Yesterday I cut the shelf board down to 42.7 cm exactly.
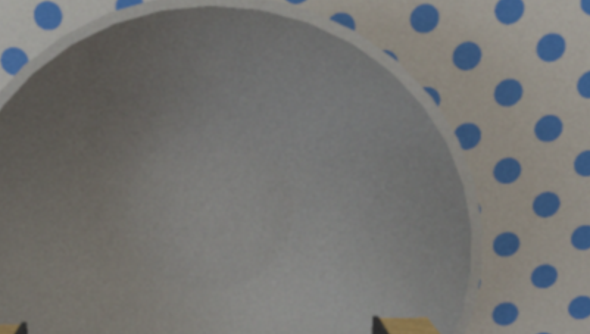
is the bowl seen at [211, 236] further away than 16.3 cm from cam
Yes
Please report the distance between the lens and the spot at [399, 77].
Approximately 14.1 cm.
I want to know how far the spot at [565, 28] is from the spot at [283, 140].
10.4 cm or so.
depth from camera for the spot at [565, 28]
Roughly 19.7 cm from the viewpoint.
